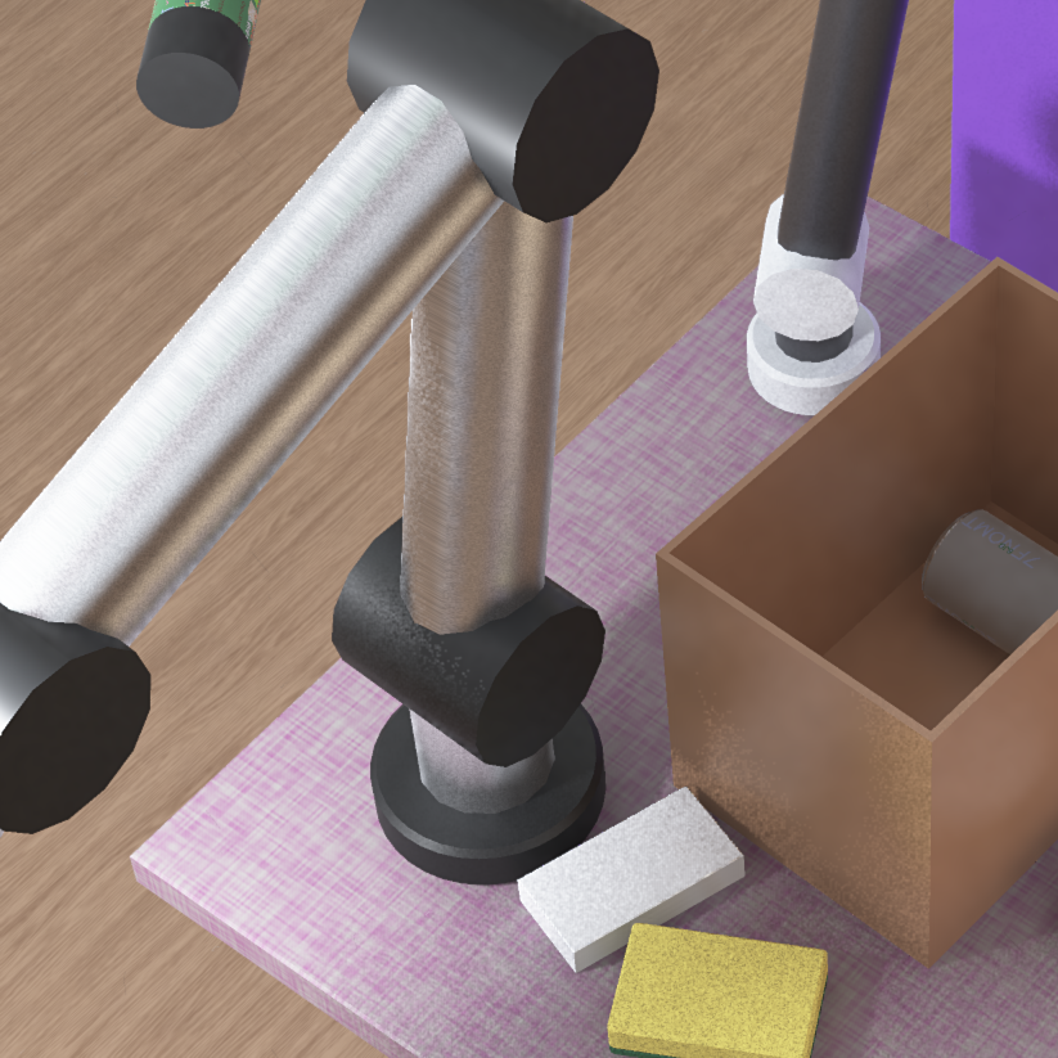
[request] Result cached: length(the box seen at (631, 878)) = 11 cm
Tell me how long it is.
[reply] 11 cm
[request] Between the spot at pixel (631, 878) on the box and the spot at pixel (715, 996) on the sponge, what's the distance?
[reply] 9 cm
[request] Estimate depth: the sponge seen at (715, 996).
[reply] 186 cm
